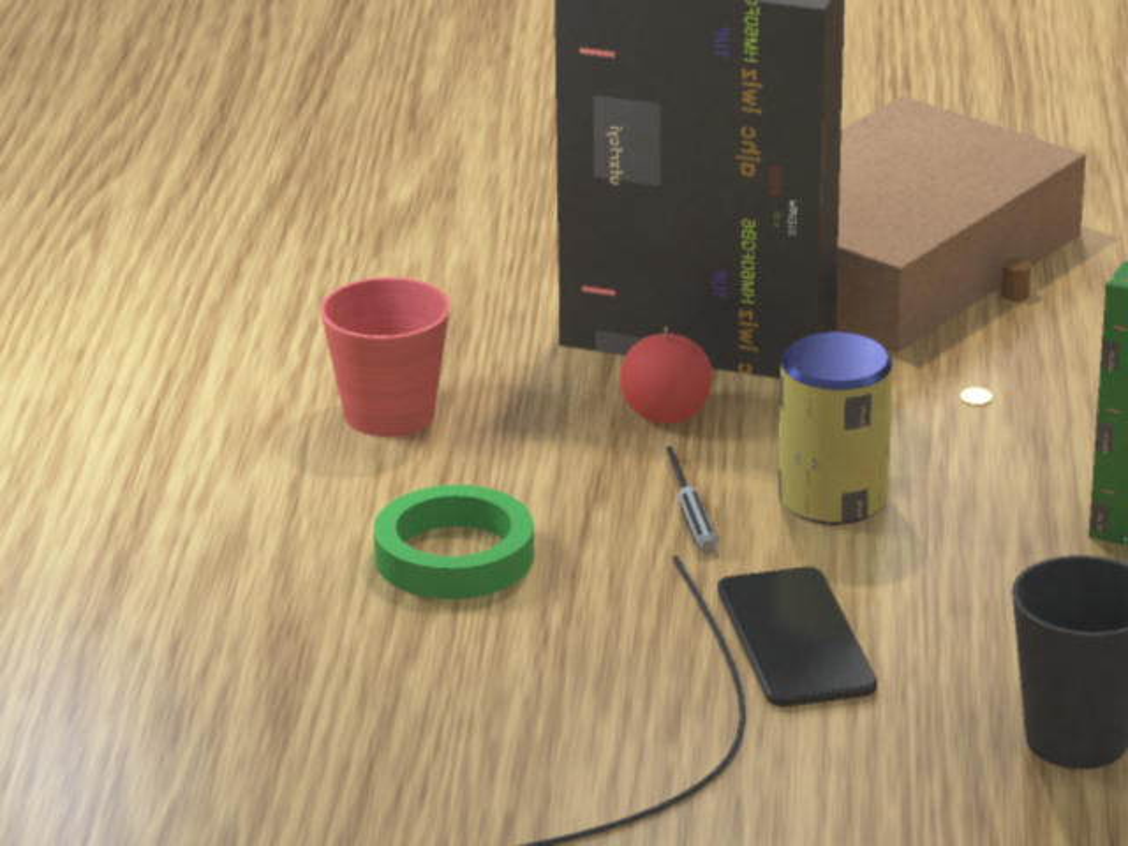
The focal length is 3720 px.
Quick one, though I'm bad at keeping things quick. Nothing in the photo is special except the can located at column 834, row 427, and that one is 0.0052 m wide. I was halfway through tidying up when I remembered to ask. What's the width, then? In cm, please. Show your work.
0.0052 m can't be right, so I'll go by the picture.
Distance ≈ 245.3 cm
Edge pixels: (780, 427), (889, 430)
Size in pixels = √((889 − 780)² + (430 − 427)²) = 109 px
True size = distance × size in pixels ÷ focal length = 245.3 × 109 ÷ 3720 = 7.2 cm
